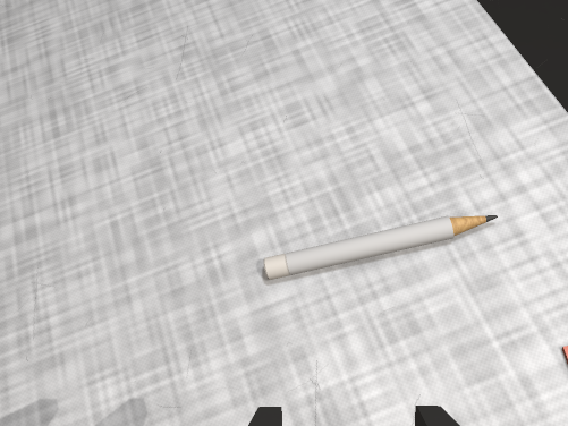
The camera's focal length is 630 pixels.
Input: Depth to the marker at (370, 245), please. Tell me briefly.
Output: Roughly 0.38m from the viewpoint.
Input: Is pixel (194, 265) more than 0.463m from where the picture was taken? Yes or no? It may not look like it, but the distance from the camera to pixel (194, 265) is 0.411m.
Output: No
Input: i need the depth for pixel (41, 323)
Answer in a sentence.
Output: The camera is 0.411m from pixel (41, 323).
